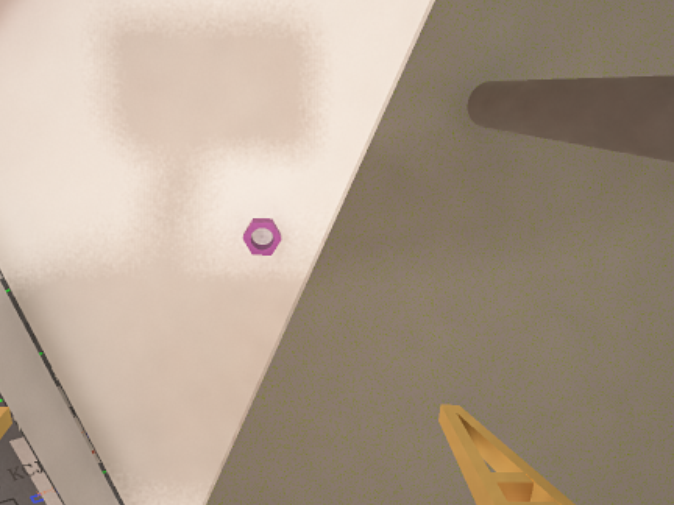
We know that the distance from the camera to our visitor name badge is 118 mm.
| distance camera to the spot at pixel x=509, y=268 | 1178 mm |
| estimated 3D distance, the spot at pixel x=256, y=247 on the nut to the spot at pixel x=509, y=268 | 1071 mm |
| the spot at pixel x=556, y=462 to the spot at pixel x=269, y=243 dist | 1429 mm |
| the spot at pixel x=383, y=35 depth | 180 mm |
